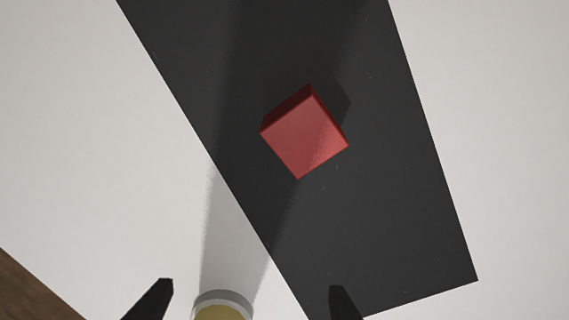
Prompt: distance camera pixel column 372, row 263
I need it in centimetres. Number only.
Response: 45.5

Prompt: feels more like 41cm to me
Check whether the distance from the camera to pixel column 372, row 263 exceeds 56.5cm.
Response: Nope

